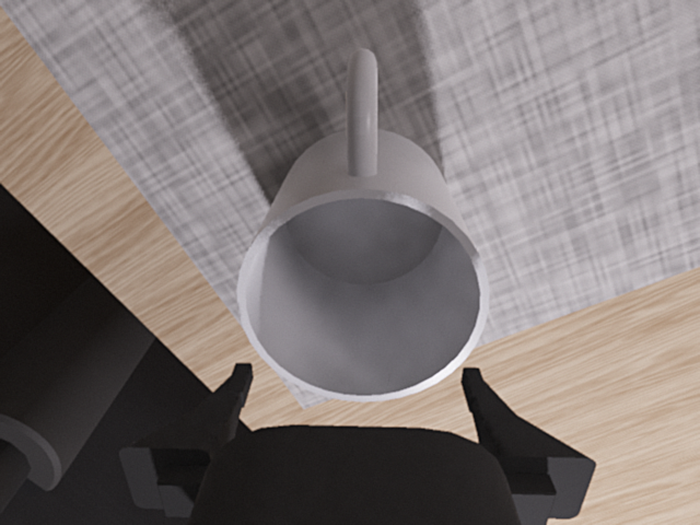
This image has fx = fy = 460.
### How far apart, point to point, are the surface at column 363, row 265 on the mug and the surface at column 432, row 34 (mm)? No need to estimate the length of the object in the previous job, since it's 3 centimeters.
116

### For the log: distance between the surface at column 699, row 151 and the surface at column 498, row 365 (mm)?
153

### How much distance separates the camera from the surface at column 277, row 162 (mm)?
227

